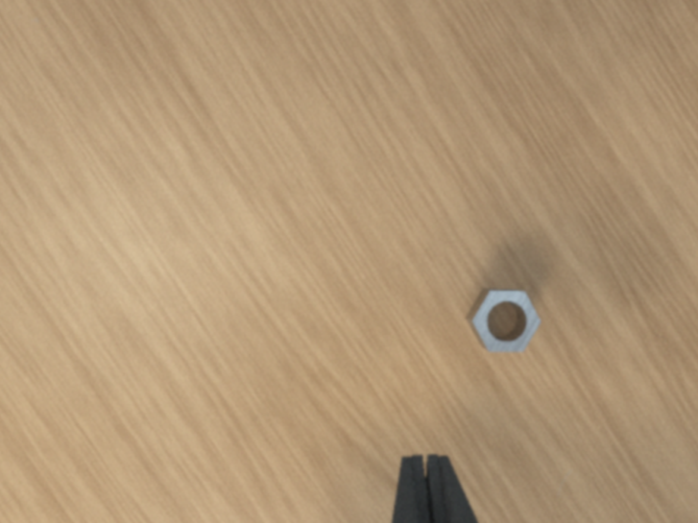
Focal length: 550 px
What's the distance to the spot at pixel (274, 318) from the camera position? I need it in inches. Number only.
7.1
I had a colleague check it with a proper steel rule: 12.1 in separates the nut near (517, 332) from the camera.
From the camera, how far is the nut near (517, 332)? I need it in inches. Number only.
12.1
